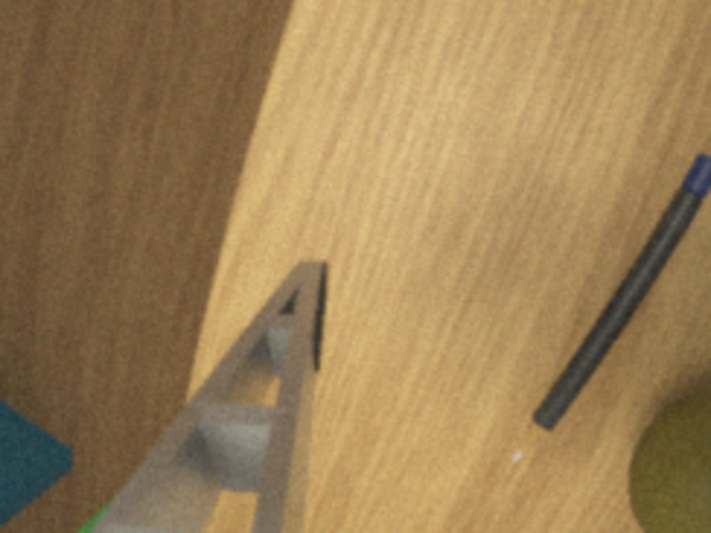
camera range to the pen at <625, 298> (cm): 17.9
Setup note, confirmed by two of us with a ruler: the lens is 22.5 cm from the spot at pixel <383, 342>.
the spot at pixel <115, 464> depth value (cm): 147.6
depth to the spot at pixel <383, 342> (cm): 22.5
